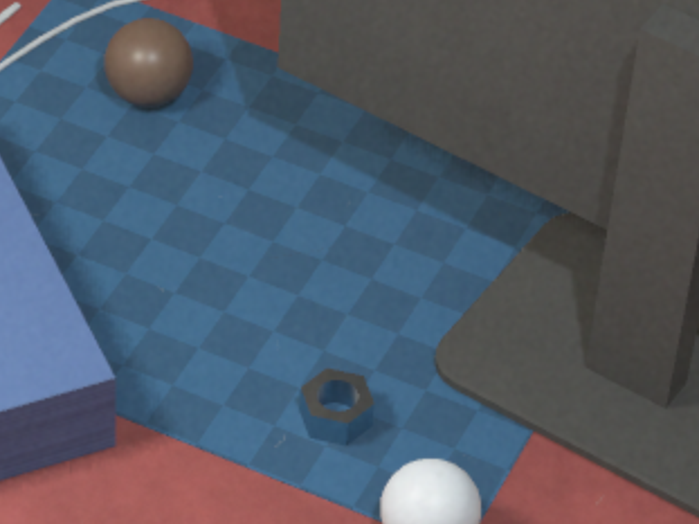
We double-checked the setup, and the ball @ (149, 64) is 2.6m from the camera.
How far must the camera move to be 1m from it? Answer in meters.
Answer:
1.6
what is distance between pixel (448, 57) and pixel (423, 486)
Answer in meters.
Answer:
0.33
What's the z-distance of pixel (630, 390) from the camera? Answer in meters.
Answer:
2.44
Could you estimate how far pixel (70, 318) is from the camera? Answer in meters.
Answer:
2.38
